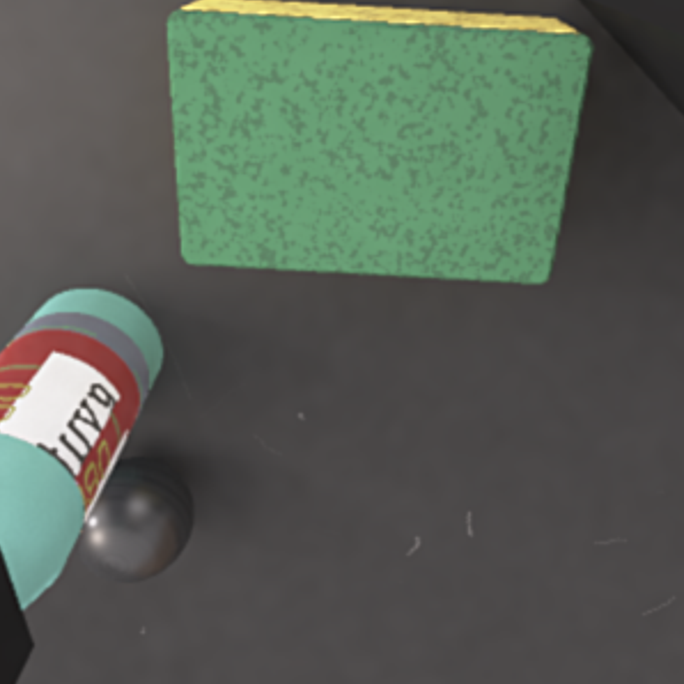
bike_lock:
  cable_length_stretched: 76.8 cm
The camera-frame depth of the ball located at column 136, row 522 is 23.3 cm.
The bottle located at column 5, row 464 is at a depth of 16.4 cm.
